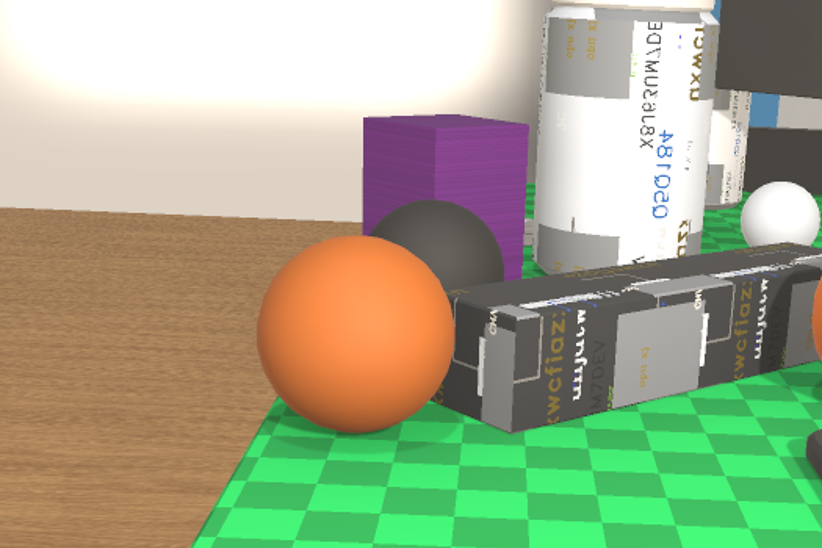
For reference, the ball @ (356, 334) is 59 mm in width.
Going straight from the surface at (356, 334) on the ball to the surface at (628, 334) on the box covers 105 mm.
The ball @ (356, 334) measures 59 mm across.
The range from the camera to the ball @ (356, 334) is 371 mm.
